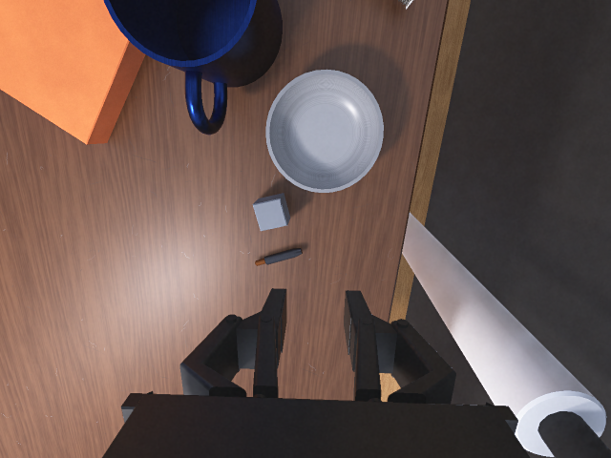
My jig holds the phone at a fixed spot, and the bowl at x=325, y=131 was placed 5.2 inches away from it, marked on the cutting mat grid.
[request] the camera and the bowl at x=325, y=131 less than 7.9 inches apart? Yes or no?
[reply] yes
